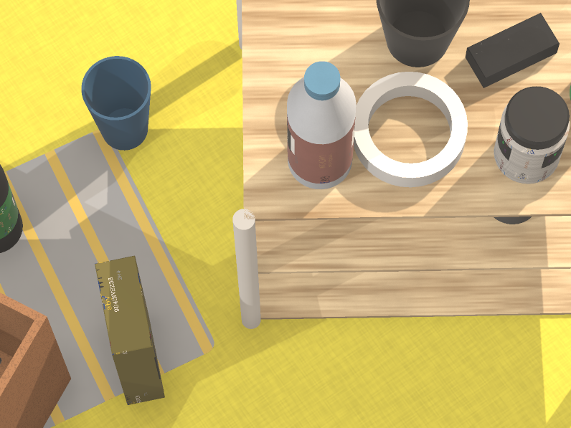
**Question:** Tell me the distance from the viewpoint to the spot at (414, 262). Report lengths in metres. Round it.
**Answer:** The spot at (414, 262) has a depth from the camera of 2 metres.

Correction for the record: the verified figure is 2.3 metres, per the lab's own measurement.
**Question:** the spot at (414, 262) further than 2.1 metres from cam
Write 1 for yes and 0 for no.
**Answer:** 1

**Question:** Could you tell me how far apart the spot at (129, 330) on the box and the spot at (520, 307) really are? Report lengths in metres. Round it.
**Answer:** Taking depth into account, the spot at (129, 330) on the box and the spot at (520, 307) are 0.5 metres apart.

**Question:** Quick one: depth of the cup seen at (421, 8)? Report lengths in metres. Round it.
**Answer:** Measured from the camera, the cup seen at (421, 8) is 2.2 metres away.

